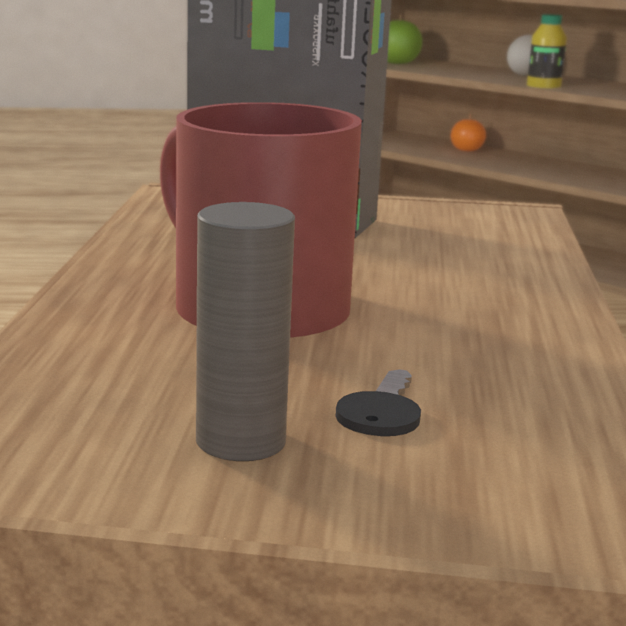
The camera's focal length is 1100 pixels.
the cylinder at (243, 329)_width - 2.7 cm
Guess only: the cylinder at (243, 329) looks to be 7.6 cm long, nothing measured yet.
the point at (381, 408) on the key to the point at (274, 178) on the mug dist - 9.5 cm
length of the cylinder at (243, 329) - 7.5 cm
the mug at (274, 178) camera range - 39.3 cm
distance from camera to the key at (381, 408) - 35 cm
